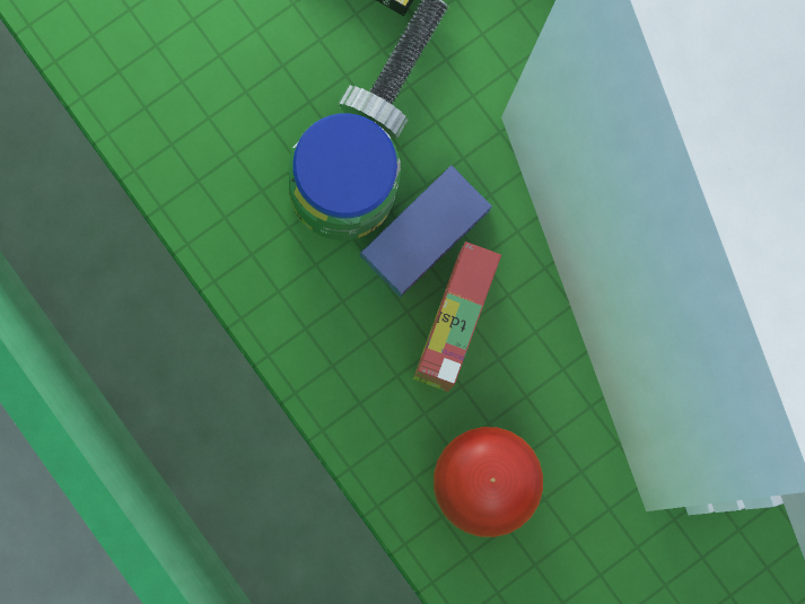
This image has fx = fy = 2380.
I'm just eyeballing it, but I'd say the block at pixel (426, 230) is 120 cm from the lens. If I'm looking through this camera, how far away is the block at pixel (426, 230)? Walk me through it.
Physical size: about 8.9 cm
Endpoints: (380, 275), (471, 186)
Size in the image = sqrt((471 - 380)^2 + (275 - 186)^2) = 127 px
Depth = focal length * physical size / size in the image = 2380 * 8.9 / 127 = 166.8 cm
